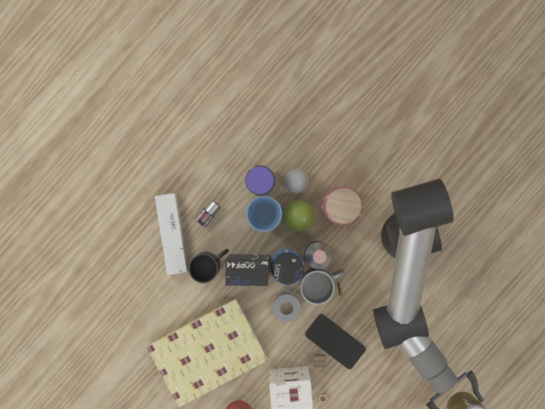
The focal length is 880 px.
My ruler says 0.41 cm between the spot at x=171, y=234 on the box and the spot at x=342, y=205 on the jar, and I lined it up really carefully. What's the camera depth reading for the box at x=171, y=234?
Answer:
about 2.07 m
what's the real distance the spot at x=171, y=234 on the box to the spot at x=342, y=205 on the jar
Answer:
About 0.41 m, going by the photo. Is 0.41 cm a typo?
